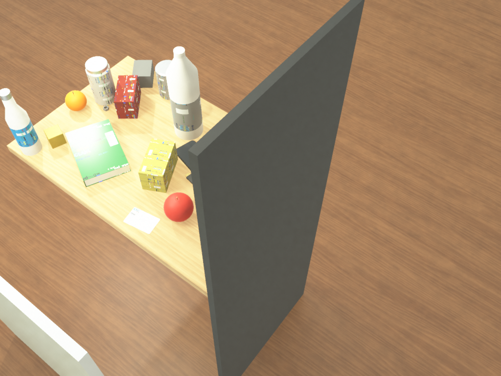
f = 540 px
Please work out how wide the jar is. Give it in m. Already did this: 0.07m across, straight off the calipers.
0.07m.
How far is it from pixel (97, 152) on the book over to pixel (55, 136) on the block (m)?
Around 0.14m.
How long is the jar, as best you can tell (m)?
Around 0.16m.
